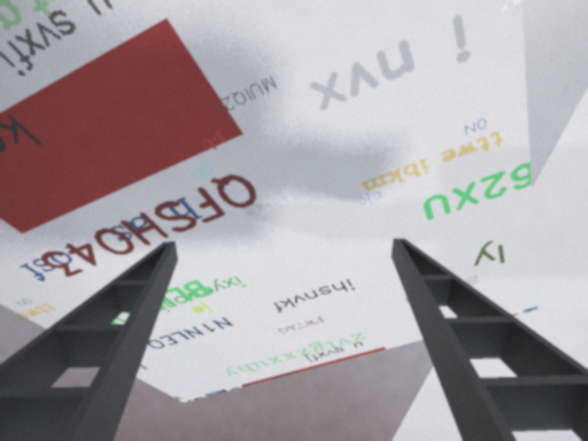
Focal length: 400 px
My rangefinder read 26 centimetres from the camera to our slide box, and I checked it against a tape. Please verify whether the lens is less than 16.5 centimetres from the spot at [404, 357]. Nope.
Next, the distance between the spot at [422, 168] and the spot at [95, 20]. ~10 centimetres.
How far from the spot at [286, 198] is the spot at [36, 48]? ~8 centimetres.
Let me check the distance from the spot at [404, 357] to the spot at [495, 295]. ~6.7 centimetres.
